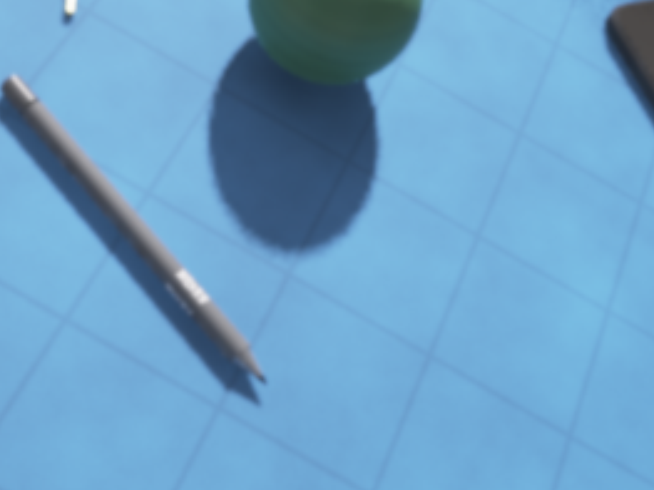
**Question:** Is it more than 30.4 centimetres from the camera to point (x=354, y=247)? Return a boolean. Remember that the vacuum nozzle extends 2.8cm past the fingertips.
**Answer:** True.

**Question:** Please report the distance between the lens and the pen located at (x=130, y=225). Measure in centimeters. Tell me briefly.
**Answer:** It's roughly 32.8 centimetres from the lens.

